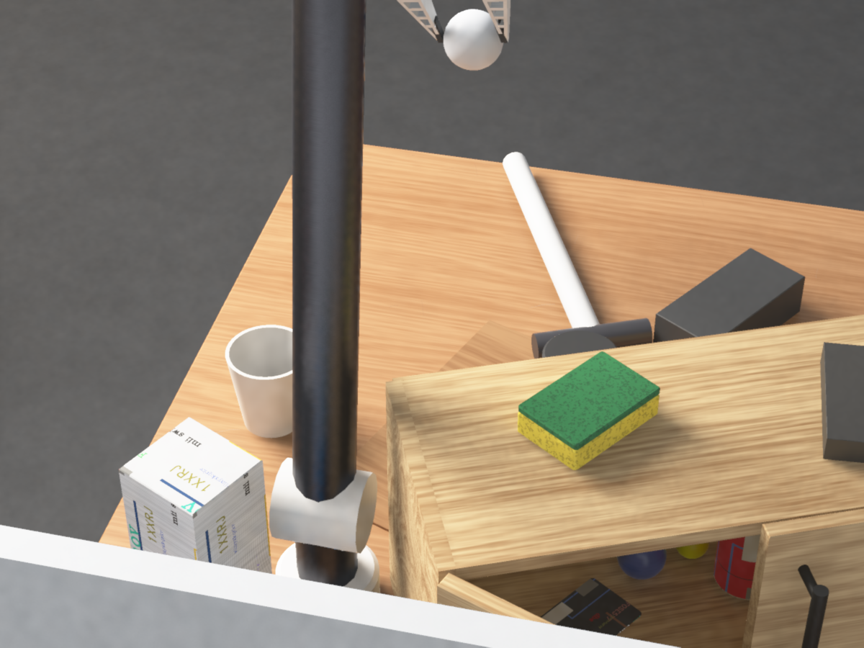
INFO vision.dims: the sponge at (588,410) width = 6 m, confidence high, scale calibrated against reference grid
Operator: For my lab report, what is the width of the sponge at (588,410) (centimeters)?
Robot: About 6 centimeters, going by the photo. Is 6 m a typo?
